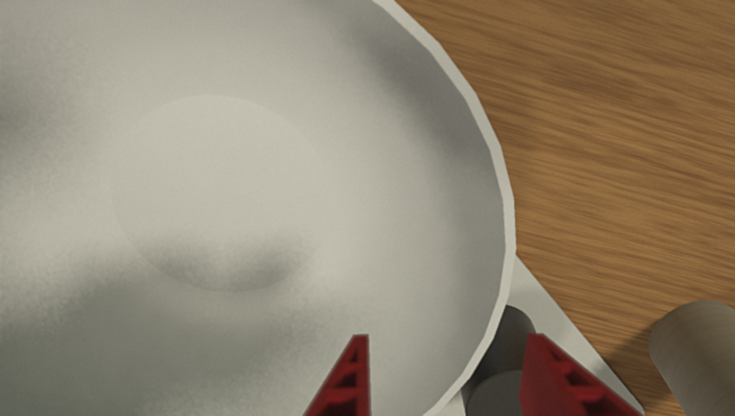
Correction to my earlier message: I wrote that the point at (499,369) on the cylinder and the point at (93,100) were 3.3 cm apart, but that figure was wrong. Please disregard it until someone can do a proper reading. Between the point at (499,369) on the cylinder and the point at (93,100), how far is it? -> 16.5 cm
